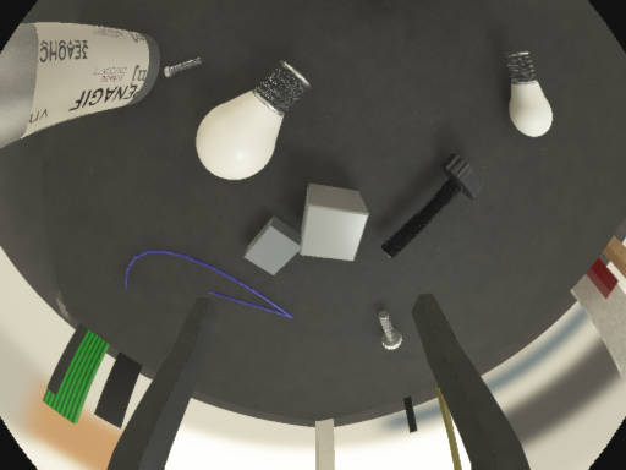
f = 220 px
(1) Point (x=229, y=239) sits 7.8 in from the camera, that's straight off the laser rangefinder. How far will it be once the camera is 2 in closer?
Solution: 5.8 in
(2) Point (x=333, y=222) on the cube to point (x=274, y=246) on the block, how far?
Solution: 2.4 in
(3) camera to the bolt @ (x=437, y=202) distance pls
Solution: 6 in
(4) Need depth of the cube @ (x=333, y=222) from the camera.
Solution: 5.6 in
